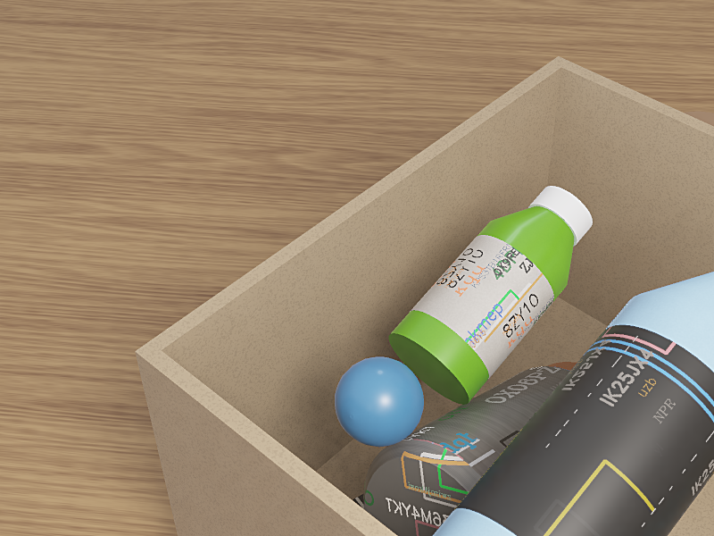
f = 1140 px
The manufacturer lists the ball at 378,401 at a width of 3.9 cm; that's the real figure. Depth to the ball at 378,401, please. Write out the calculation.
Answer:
Actual size = 3.9 cm (given)
Opposite edges: (347, 433), (410, 370)
Size in pixels = √((410 - 347)² + (433 - 370)²) = 89 px
Depth = focal length × actual size / size in pixels = 1140 × 3.9 / 89 = 50.0 cm
